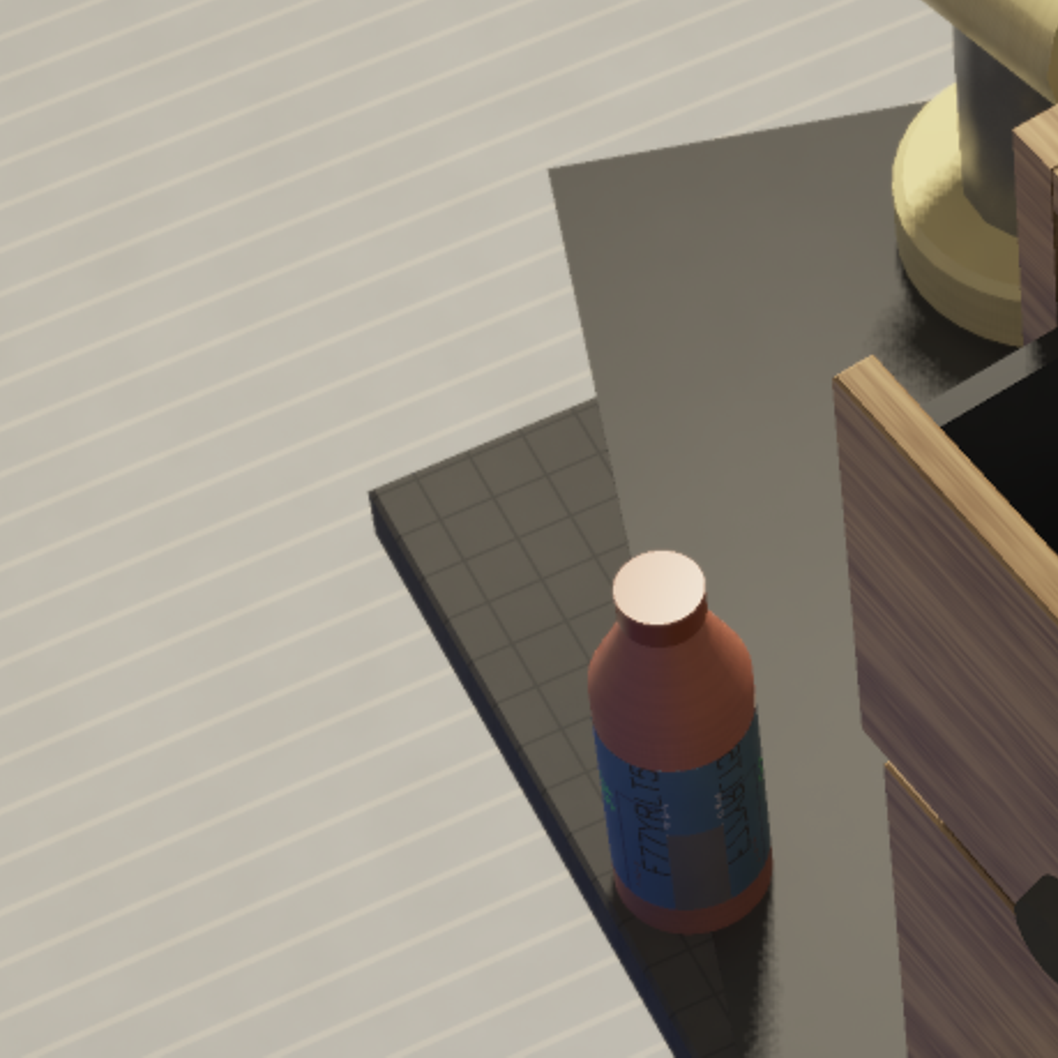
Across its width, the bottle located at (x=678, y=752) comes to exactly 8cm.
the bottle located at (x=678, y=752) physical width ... 8cm
